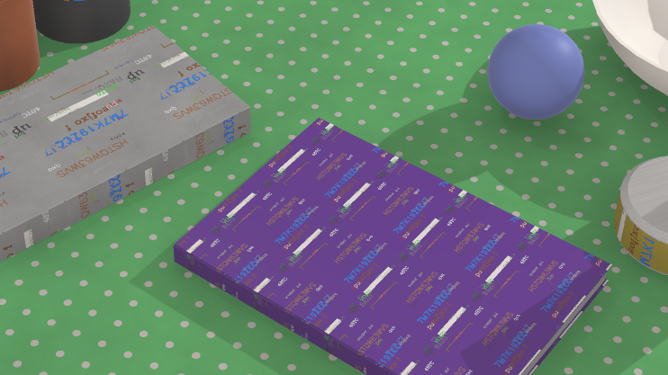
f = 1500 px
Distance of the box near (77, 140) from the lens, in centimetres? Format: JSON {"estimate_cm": 101}
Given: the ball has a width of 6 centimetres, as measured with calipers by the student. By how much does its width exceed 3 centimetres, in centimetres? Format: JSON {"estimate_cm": 3}
